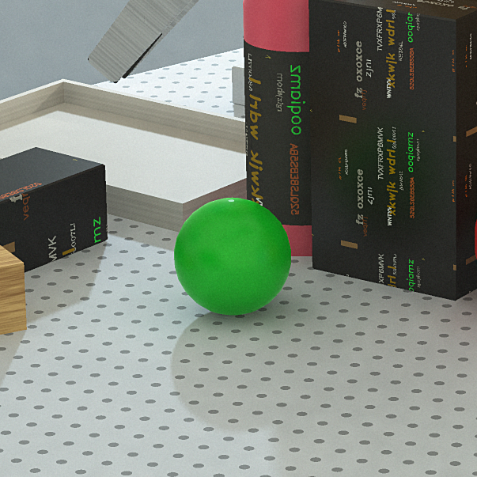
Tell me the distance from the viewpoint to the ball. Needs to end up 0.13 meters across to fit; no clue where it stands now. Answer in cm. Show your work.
Real span ≈ 5.0 cm
Edges: (174, 256), (290, 256)
Apparent span = 290 - 174 = 116 px
Focal length ≈ 2960 px
Distance = focal length * real span / apparent span = 2960 * 5.0 / 116 = 127.6 cm
